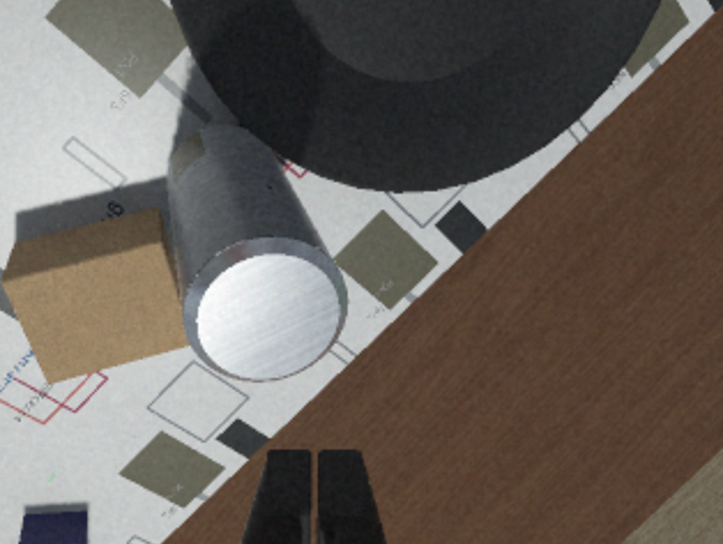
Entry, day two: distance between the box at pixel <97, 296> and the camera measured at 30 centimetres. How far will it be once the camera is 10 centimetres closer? 20 centimetres
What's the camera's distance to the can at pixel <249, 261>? 20.9 centimetres
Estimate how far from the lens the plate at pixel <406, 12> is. 32 centimetres
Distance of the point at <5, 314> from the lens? 33.4 centimetres
